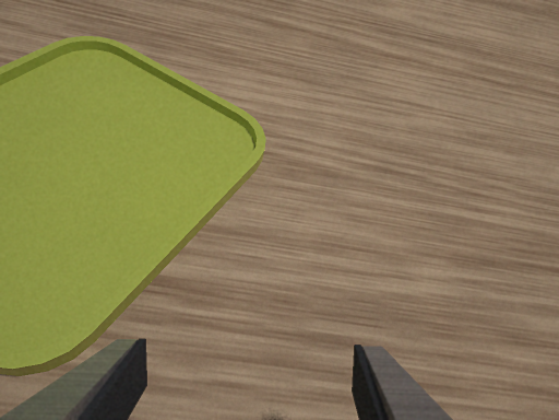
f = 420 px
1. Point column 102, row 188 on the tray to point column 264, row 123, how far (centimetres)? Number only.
12.6
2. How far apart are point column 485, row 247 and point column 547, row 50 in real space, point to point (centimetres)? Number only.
33.9
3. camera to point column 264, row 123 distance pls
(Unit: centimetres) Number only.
31.2
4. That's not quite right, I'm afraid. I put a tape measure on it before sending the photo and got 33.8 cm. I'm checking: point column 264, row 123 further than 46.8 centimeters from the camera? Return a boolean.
false
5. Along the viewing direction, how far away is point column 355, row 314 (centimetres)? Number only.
24.9
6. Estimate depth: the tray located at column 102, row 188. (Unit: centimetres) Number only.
26.5
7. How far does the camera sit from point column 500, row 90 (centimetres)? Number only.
44.2
